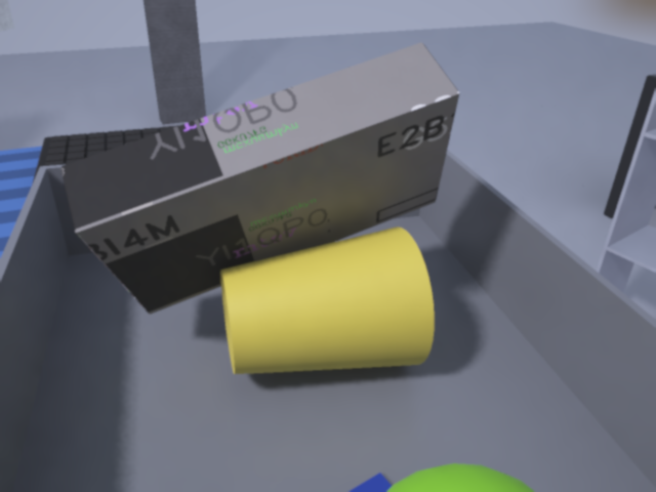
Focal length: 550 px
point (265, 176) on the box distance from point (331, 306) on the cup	0.073 metres.
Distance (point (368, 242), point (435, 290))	0.116 metres.
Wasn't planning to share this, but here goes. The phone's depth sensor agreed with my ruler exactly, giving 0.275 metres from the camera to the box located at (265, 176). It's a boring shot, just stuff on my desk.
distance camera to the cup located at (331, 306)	0.3 metres.
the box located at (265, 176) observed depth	0.275 metres.
